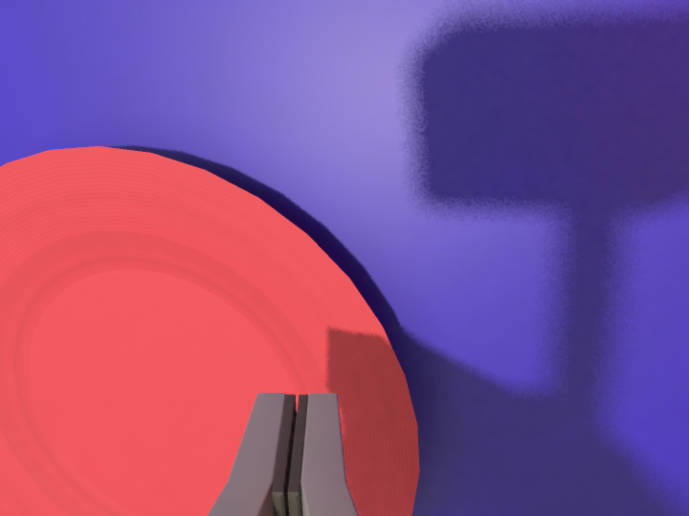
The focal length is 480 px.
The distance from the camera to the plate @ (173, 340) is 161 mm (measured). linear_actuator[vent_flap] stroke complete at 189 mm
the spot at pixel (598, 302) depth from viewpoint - 132 mm
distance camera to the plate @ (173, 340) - 161 mm
